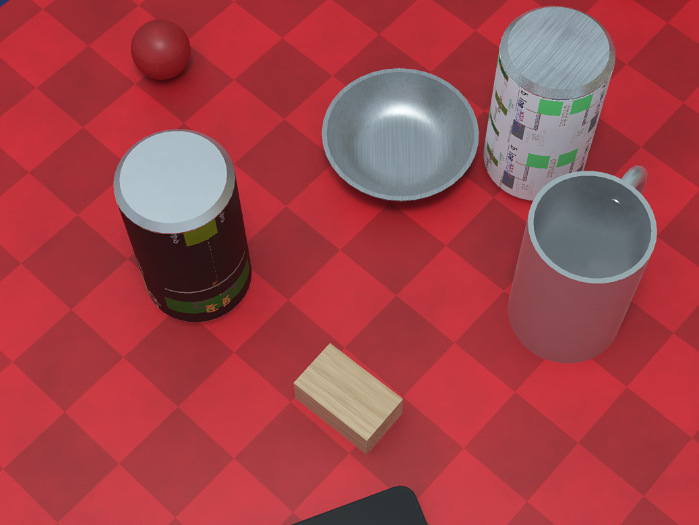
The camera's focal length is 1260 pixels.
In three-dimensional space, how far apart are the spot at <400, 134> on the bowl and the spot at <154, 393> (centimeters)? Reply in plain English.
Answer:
The vector from the spot at <400, 134> on the bowl to the spot at <154, 393> has a length of 23.4 cm.
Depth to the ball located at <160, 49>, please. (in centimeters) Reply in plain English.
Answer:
Seen from the camera, the ball located at <160, 49> lies at a depth of 82.8 cm.
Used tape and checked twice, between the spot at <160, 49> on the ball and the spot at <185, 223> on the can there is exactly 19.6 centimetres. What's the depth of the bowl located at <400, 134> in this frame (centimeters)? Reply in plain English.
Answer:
Relative to the camera, the bowl located at <400, 134> sits at a depth of 81.3 cm.
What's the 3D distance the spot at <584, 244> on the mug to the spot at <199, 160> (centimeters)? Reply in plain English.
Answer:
The distance from the spot at <584, 244> on the mug to the spot at <199, 160> is 23.5 cm.
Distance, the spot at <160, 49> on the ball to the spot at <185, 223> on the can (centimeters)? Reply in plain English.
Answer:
In the real scene, the spot at <160, 49> on the ball and the spot at <185, 223> on the can are separated by 19.6 cm, point to point.
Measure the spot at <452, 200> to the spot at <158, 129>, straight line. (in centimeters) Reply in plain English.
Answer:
The vector from the spot at <452, 200> to the spot at <158, 129> has a length of 19.7 cm.
